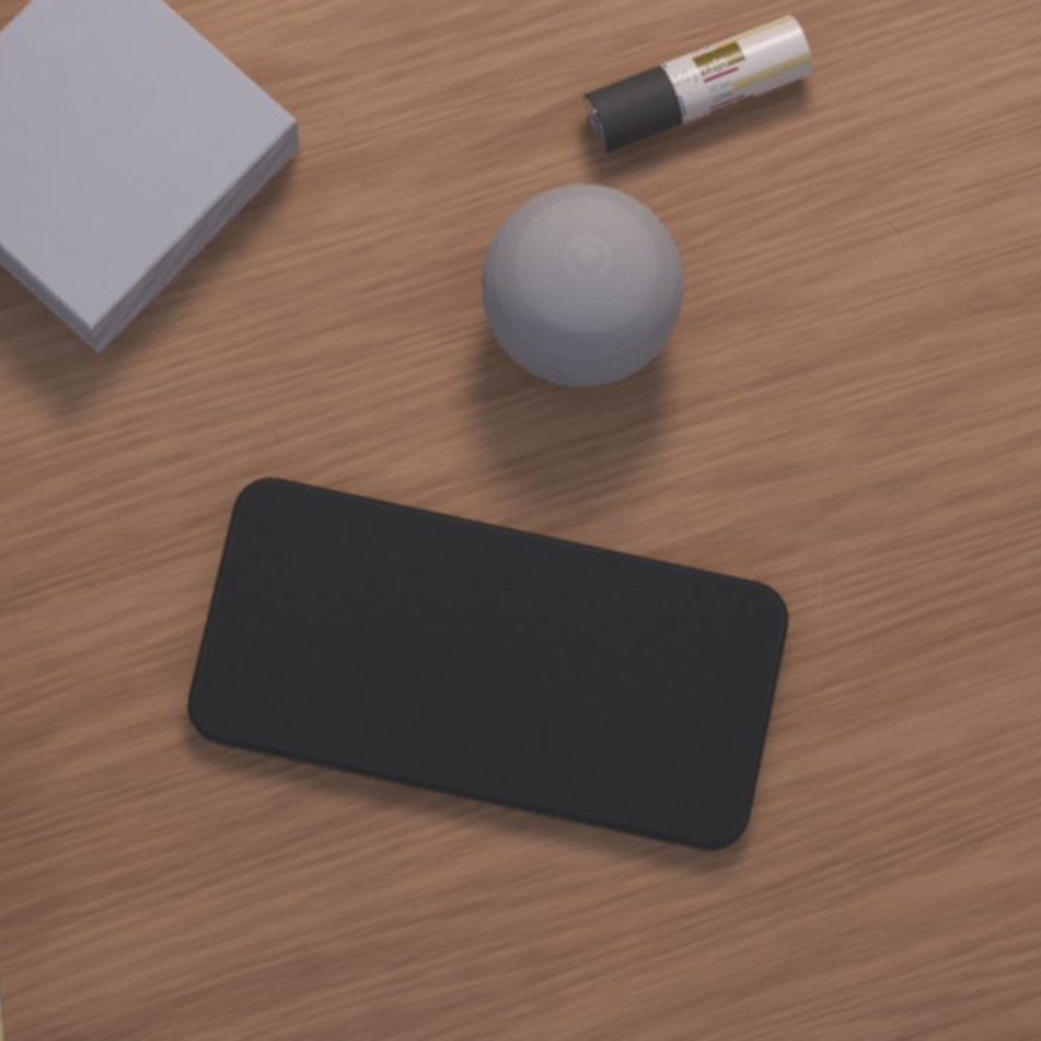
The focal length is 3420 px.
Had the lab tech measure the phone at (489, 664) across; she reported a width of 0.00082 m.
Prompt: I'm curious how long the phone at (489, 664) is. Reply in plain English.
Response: Approximately 0.16 m.

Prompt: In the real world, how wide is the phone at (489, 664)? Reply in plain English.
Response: 0.00082 m can't be right. It looks like about 0.077 m.

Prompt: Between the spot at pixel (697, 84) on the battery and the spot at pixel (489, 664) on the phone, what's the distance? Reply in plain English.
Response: I'd say 0.178 m.

